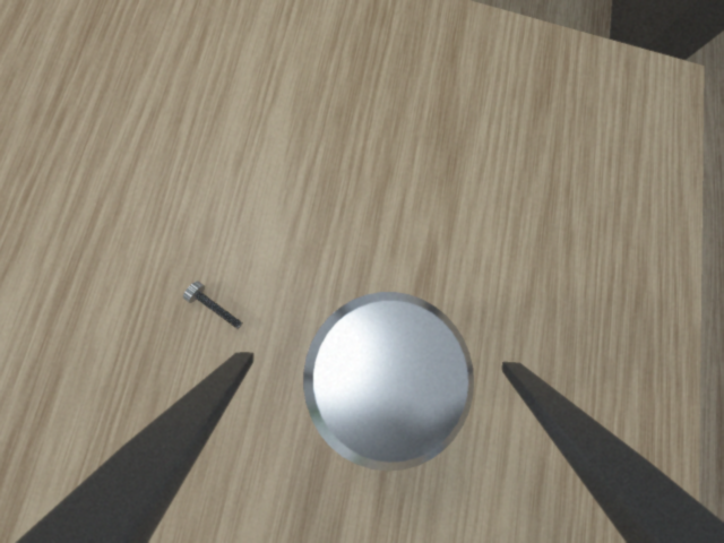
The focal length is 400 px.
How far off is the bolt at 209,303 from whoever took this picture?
Somewhere near 9.9in.
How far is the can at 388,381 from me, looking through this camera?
5.8in from the camera.
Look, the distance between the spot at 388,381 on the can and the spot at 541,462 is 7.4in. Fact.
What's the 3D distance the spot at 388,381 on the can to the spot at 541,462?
You said it's 7.4in.
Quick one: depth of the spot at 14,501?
That's 9in.
